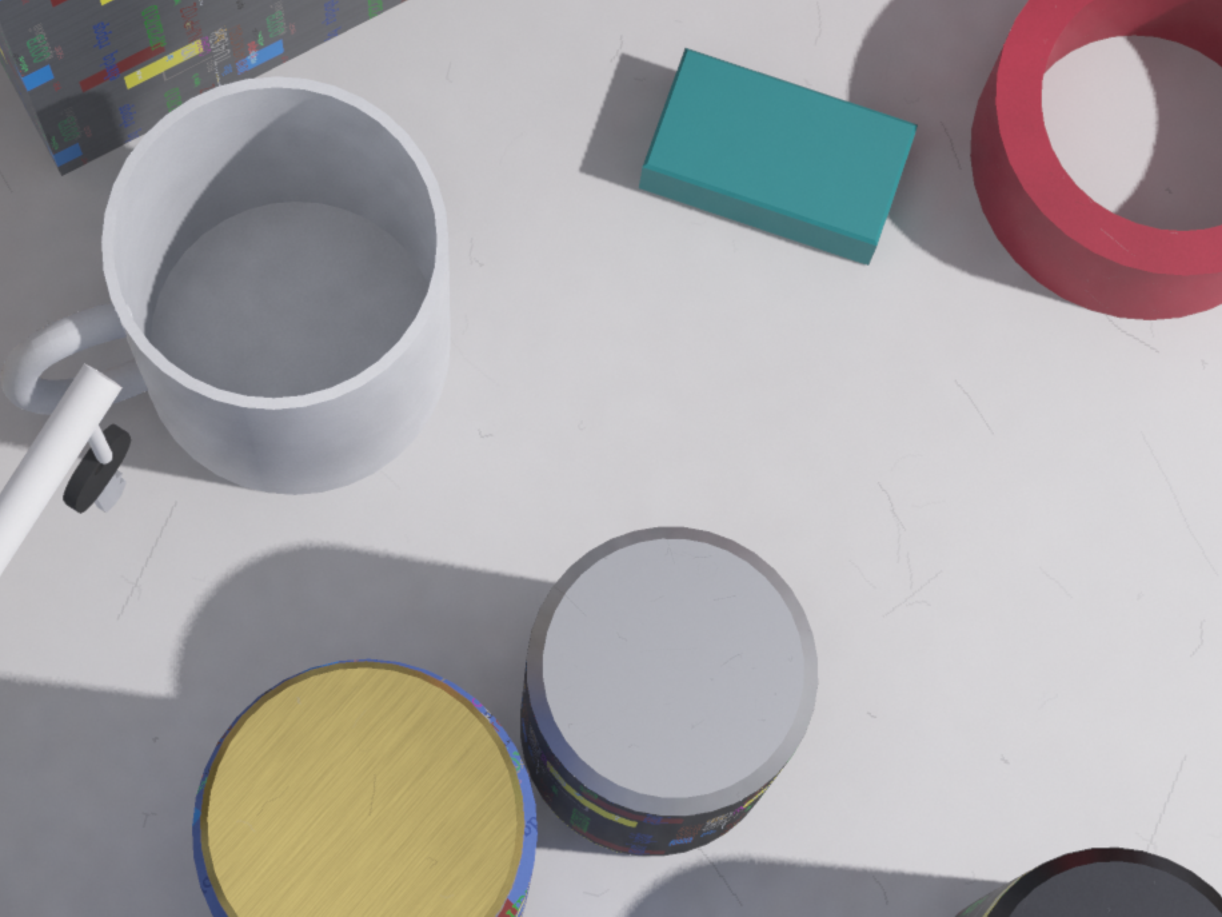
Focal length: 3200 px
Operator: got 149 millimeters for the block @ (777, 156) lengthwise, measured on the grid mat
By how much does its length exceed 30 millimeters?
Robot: 119 millimeters
